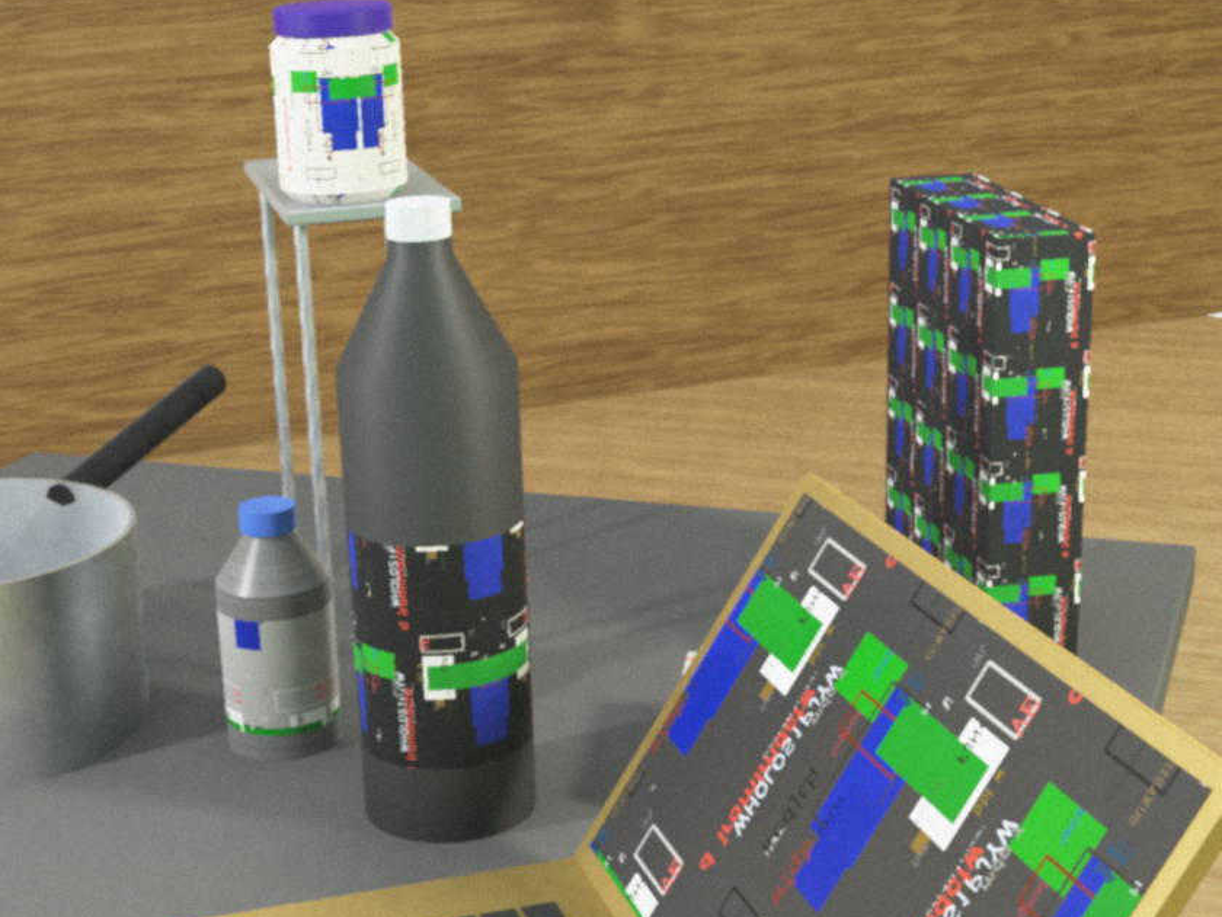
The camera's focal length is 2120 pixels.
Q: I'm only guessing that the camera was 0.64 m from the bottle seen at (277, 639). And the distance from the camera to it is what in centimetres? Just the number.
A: 112.5
